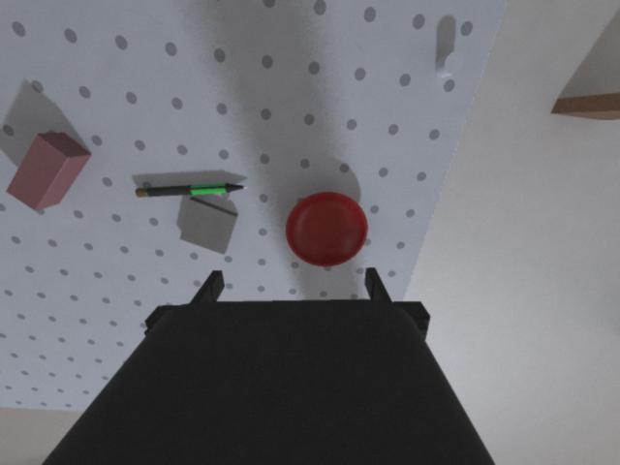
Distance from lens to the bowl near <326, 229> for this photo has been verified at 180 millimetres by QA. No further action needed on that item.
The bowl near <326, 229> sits 180 millimetres from the camera.
